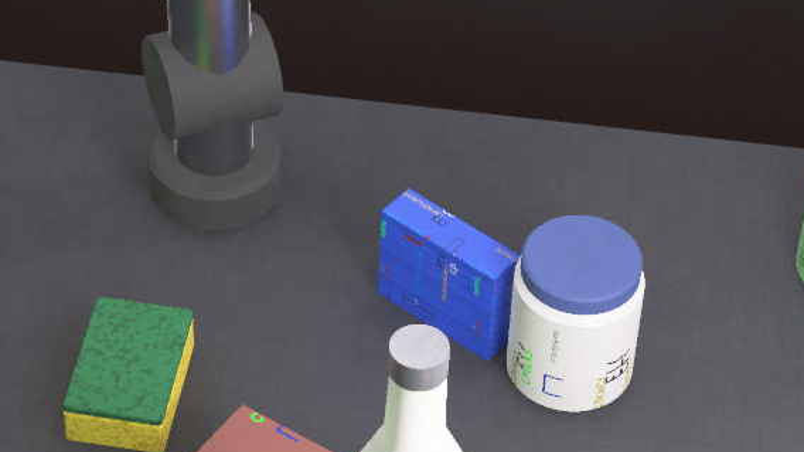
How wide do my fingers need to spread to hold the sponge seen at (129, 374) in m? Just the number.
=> 0.07
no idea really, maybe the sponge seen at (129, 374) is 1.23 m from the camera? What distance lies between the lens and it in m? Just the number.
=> 1.73
